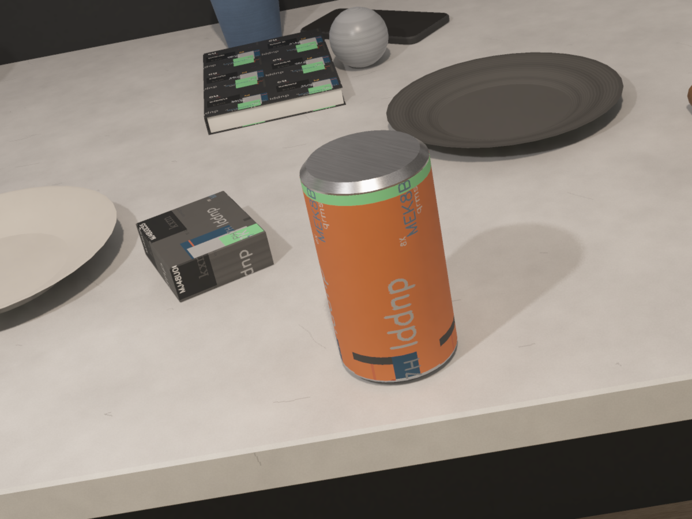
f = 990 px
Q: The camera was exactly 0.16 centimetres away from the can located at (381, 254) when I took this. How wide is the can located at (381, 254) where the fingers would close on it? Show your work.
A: 0.16 centimetres can't be right, so I'll go by the picture.
Distance ≈ 50.7 cm
Edges: (320, 267), (442, 246)
Apparent size = √((442 - 320)² + (267 - 246)²) = 124 px
Actual size = distance × apparent size / focal length = 50.7 × 124 / 990 = 6.4 cm
